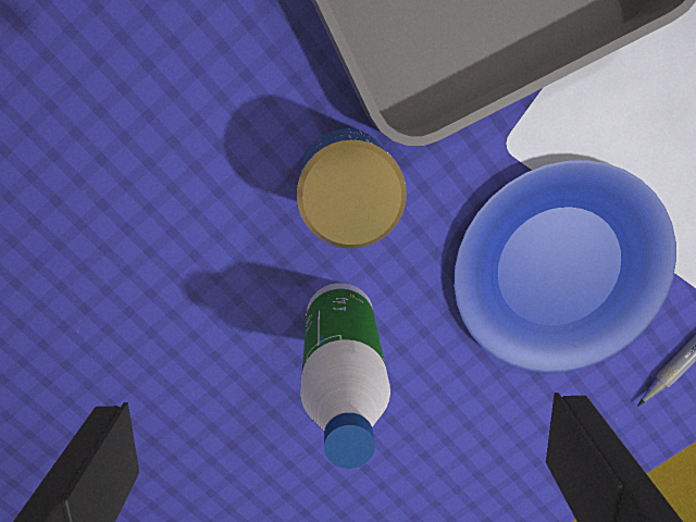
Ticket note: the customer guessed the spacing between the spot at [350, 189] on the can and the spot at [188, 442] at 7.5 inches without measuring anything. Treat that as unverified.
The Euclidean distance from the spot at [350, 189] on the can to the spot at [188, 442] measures 13 inches.
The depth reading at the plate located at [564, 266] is 19.9 inches.
